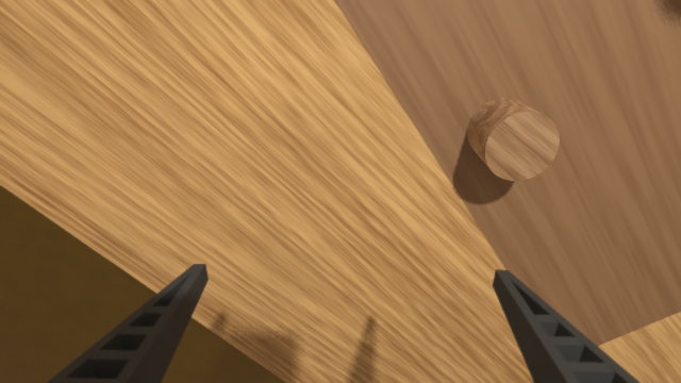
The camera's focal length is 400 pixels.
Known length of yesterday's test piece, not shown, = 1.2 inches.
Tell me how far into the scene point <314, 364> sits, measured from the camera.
Roughly 11.7 inches
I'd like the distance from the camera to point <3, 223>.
Roughly 48.4 inches
